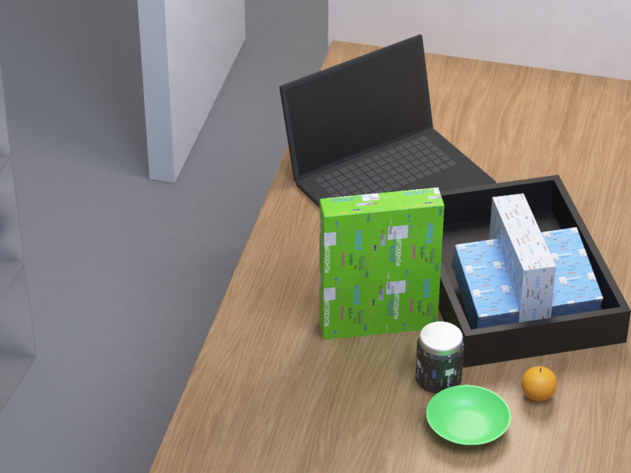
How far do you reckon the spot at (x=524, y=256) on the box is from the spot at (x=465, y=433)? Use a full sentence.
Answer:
A string stretched from the spot at (x=524, y=256) on the box to the spot at (x=465, y=433) would measure 0.34m.
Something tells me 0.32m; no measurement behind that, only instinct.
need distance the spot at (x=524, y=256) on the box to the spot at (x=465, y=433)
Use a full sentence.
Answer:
The distance from the spot at (x=524, y=256) on the box to the spot at (x=465, y=433) is 0.34m.
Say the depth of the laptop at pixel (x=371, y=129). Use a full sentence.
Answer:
The laptop at pixel (x=371, y=129) has a depth from the camera of 3.81m.
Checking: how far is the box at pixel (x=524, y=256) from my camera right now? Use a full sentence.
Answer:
The camera is separated from the box at pixel (x=524, y=256) by 3.35m.
